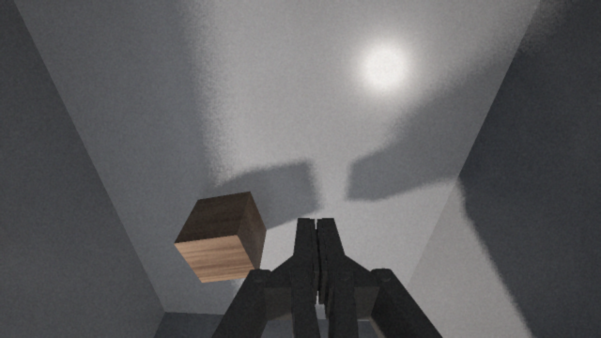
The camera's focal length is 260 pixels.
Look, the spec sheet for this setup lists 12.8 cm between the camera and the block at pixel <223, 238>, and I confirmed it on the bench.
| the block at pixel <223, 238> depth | 12.8 cm |
